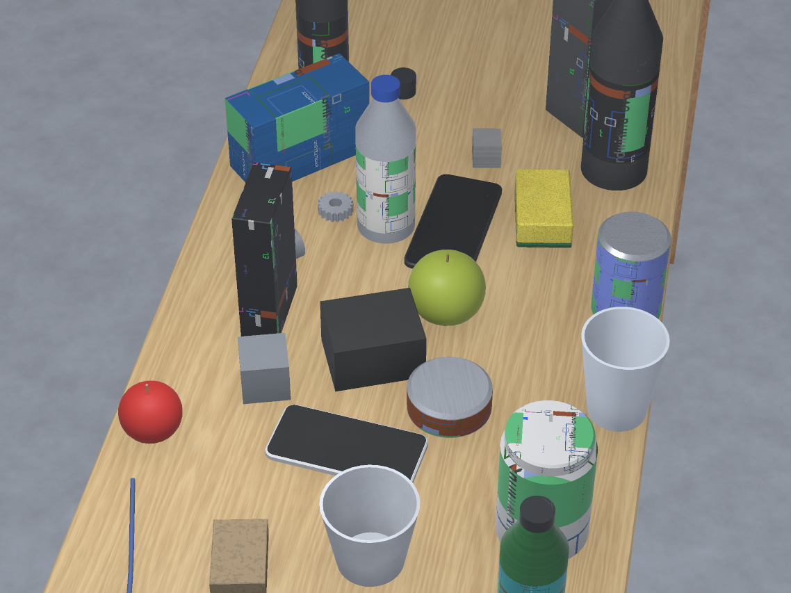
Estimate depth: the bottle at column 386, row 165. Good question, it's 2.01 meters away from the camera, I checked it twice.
2.01 meters
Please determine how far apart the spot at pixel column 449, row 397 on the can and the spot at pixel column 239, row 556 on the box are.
0.27 meters
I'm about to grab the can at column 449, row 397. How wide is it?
0.08 meters
